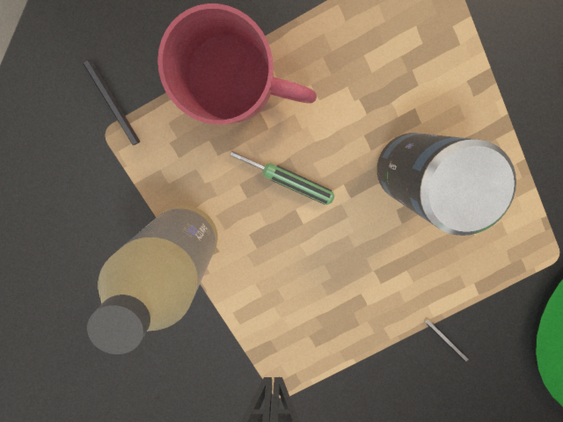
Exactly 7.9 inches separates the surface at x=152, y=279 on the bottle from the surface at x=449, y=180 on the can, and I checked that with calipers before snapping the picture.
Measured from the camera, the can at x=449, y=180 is 9.8 inches away.
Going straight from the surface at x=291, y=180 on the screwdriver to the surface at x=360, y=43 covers 5.4 inches.
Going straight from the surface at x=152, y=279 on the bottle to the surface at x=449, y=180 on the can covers 7.9 inches.
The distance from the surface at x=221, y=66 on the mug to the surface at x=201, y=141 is 2.7 inches.
